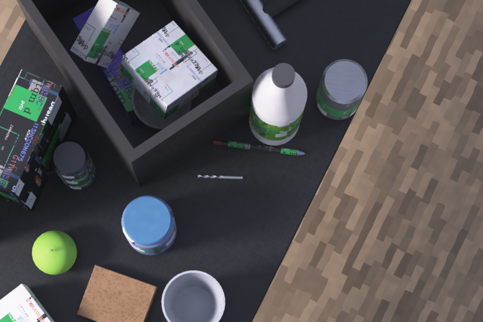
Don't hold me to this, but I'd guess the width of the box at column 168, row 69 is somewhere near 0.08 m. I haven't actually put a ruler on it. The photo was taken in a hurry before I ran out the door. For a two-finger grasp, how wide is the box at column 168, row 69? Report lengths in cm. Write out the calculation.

Depth ≈ 192.6 cm
Endpoints: (140, 93), (195, 45)
Span in the image = sqrt((195 - 140)^2 + (93 - 45)^2) = 73 px
Focal length ≈ 1370 px
Physical span = depth * span in the image / focal length = 192.6 * 73 / 1370 = 10.3 cm
